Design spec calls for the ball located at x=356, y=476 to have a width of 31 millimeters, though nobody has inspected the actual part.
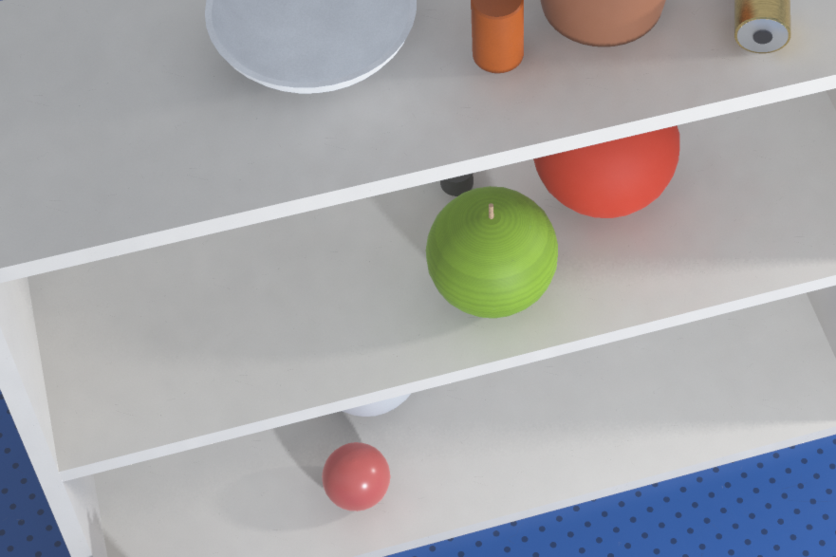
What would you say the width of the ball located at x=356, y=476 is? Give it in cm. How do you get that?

Distance from the camera ~ 111.8 cm
Edge pixels: (332, 501), (380, 452)
Size in the image = sqrt((380 - 332)**2 + (501 - 452)**2) = 69 px
Focal length ~ 1930 px
True size = distance from the camera * size in the image / focal length = 111.8 * 69 / 1930 = 4.0 cm
